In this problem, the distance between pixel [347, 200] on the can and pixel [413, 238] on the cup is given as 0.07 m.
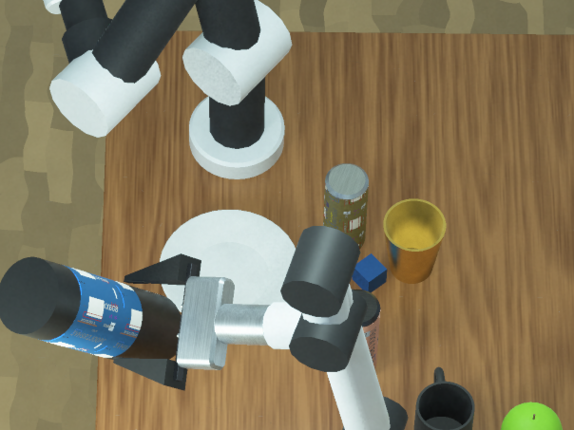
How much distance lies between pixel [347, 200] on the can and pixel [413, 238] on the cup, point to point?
0.07 m.
